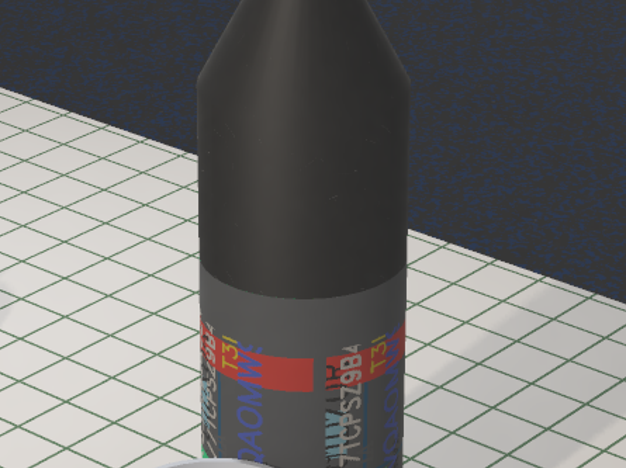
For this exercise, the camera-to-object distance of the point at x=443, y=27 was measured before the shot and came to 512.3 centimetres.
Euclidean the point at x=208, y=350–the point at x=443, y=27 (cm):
388.5
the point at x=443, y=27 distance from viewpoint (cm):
512.3
